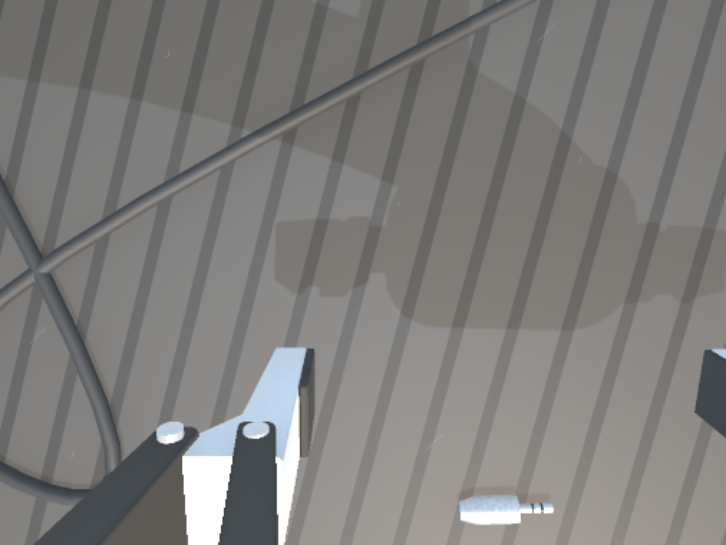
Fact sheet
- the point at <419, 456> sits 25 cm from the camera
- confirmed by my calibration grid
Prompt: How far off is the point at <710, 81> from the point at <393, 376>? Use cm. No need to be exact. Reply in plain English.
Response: Between the point at <393, 376> and the point at <710, 81>, the distance is 20 cm.

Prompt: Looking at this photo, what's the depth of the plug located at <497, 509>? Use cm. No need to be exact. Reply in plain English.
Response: The camera depth at the plug located at <497, 509> is 24 cm.

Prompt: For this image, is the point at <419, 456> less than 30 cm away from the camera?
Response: yes

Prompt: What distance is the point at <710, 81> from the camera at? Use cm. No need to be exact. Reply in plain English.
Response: The point at <710, 81> has a depth from the camera of 23 cm.

